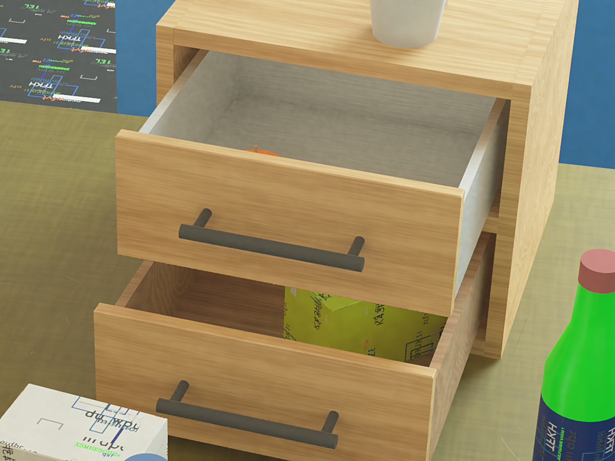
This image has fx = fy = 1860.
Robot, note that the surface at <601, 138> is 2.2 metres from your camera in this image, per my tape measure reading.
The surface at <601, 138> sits 2.2 metres from the camera.
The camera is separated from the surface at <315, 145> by 1.37 metres.
